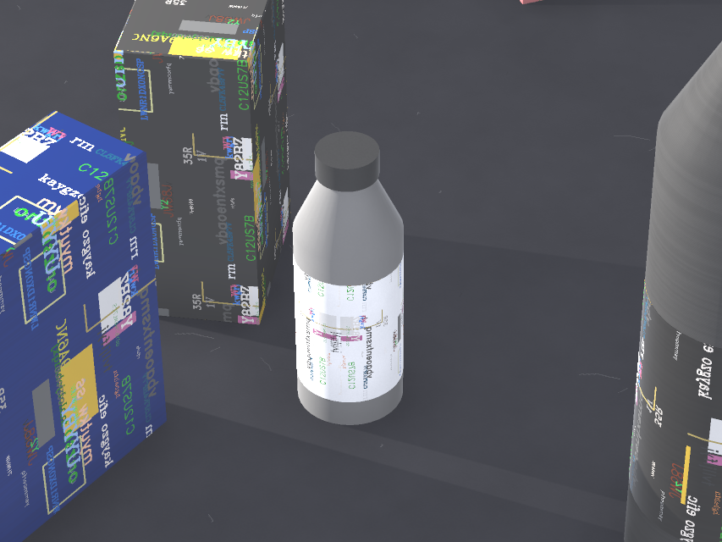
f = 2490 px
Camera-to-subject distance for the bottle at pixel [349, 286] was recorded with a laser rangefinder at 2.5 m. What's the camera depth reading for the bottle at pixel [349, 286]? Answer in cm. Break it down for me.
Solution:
Distance from the camera ≈ 250.0 cm (your figure)
There's nothing to calculate: the depth is 250.0 cm.
